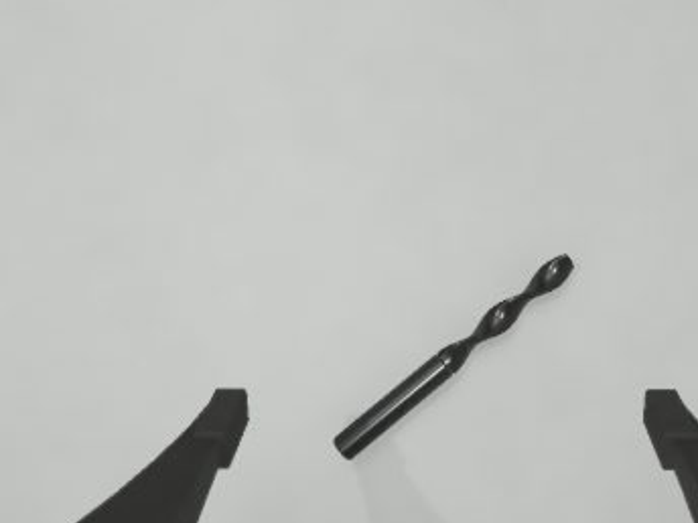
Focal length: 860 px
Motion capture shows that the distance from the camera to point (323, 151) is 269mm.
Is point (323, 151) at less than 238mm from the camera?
No.

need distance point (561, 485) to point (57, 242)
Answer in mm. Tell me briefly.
The segment joining point (561, 485) and point (57, 242) has a length of 170mm.

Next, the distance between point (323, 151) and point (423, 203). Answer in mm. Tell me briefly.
In the real scene, point (323, 151) and point (423, 203) are separated by 35mm, point to point.

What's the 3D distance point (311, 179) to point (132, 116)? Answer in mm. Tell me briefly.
Going straight from point (311, 179) to point (132, 116) covers 57mm.

